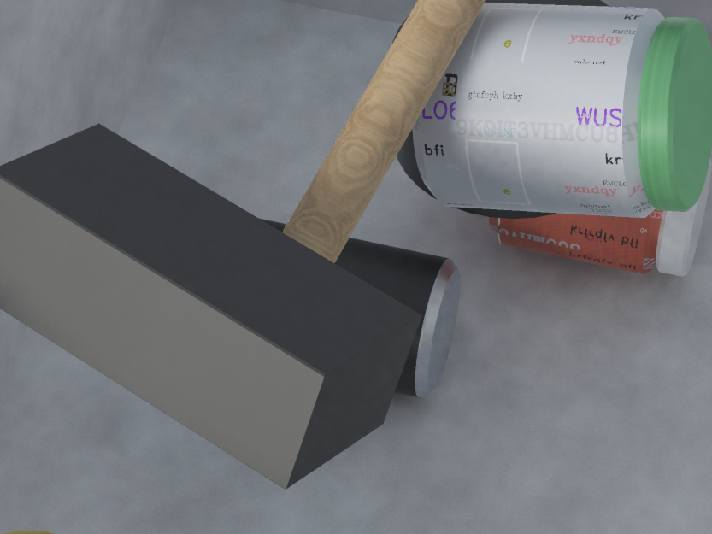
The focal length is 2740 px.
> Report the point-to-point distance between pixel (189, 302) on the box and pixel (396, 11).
~434mm
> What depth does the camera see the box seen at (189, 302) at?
It's about 1037mm away.
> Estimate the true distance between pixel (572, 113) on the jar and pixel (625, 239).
That's roughly 172mm.
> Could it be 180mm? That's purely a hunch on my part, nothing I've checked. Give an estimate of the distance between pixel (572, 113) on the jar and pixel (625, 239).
172mm or so.
